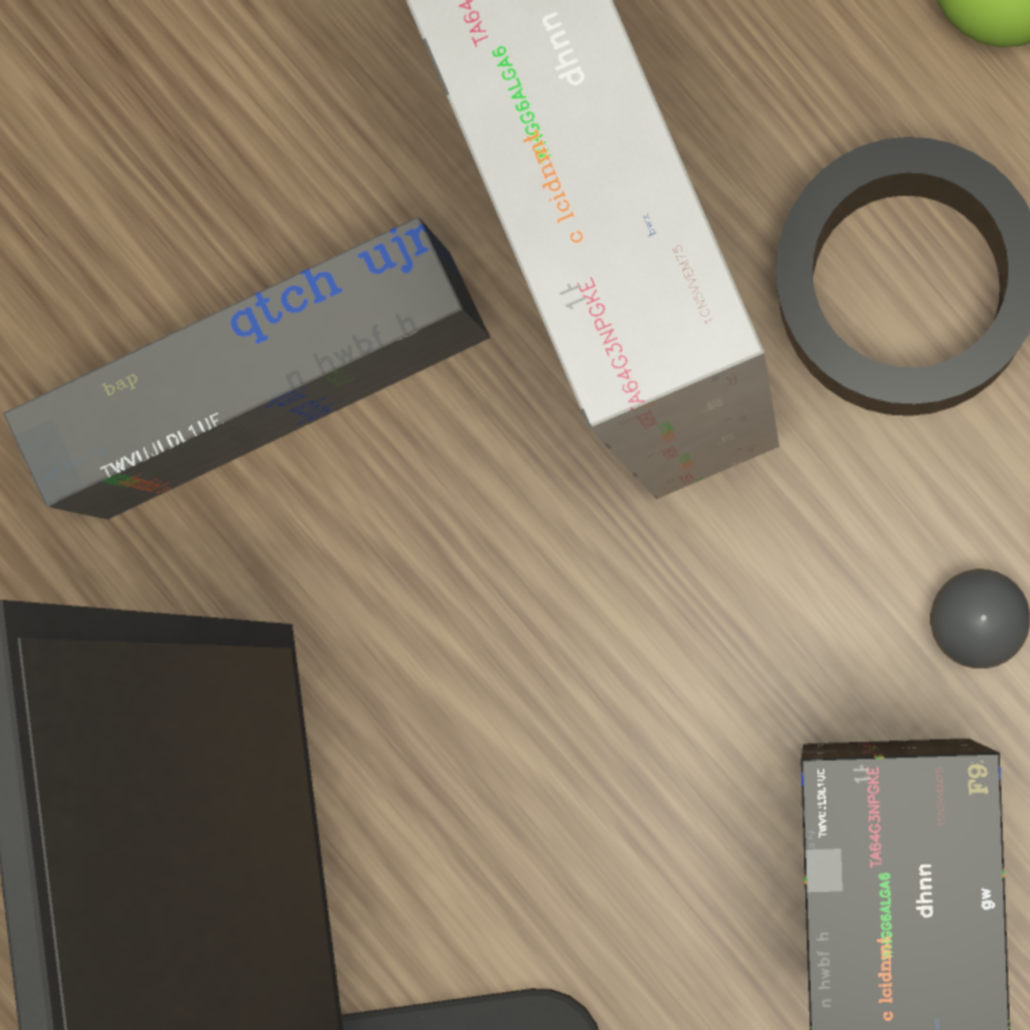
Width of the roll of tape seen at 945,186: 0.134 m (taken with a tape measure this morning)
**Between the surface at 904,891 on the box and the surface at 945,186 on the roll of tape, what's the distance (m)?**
0.383

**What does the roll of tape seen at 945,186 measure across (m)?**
0.134

